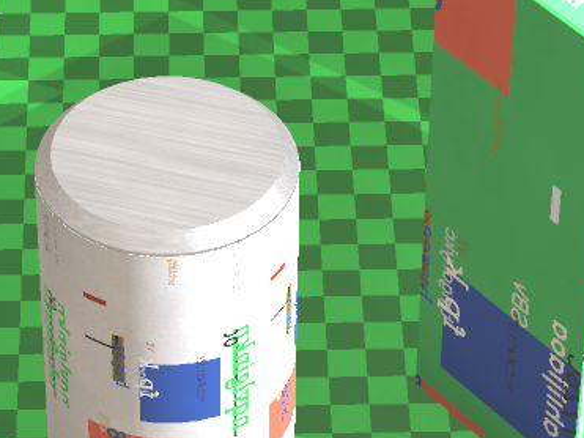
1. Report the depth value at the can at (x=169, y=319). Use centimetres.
Somewhere near 84.3cm.
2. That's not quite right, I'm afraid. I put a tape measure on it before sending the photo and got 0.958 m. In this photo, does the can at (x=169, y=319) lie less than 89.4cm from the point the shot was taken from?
No.
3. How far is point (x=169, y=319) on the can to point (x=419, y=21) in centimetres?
It comes to 29.9cm.
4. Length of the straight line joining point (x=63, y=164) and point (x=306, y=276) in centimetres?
Straight line: 18.6cm.
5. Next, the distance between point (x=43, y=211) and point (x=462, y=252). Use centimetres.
14.3cm
